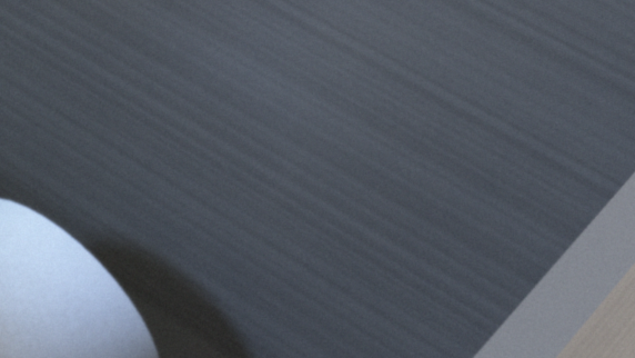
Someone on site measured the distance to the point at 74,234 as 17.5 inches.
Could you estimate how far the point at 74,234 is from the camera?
17.5 inches

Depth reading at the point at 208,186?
about 15.3 inches

